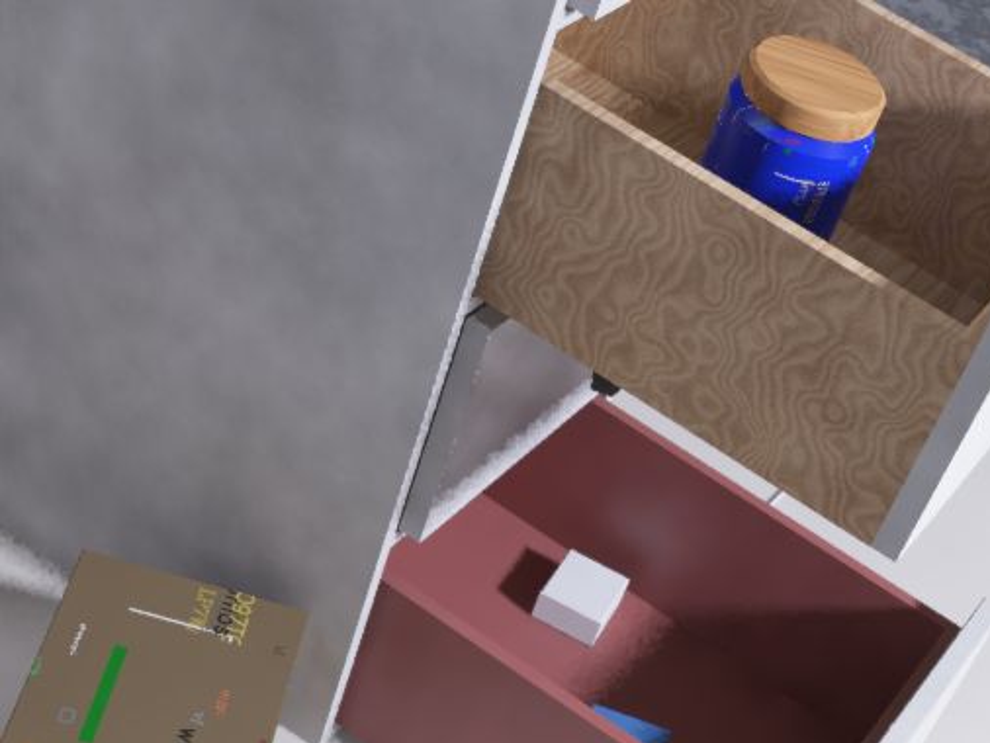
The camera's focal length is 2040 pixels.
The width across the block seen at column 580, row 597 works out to 39 mm.
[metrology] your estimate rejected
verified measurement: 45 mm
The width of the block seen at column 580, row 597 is 45 mm.
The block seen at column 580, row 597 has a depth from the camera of 1303 mm.
